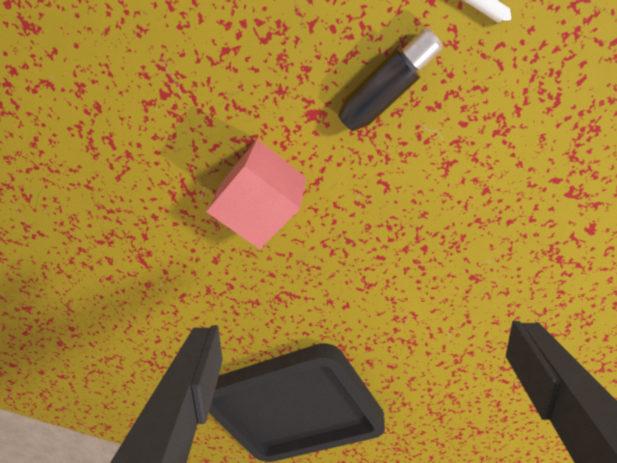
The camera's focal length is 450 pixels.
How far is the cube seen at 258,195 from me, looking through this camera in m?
0.195
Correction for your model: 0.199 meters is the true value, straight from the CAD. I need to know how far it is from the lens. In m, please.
0.199
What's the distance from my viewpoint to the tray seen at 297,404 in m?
0.323
